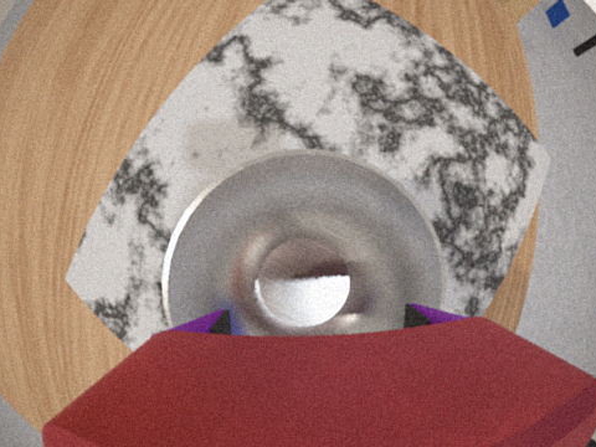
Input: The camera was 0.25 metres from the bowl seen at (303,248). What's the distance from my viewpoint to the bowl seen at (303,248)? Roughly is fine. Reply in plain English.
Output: Based on your figure, 0.25 metres.
